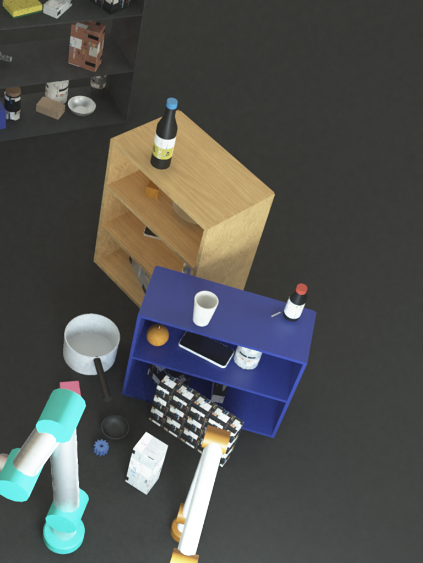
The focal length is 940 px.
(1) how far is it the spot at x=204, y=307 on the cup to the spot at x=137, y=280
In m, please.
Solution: 0.61 m
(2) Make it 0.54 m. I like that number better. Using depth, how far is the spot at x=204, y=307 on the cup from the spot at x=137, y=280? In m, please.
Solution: 0.61 m
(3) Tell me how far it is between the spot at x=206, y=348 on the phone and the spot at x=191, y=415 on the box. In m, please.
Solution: 0.21 m
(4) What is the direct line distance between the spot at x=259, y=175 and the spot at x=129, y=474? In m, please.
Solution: 1.45 m
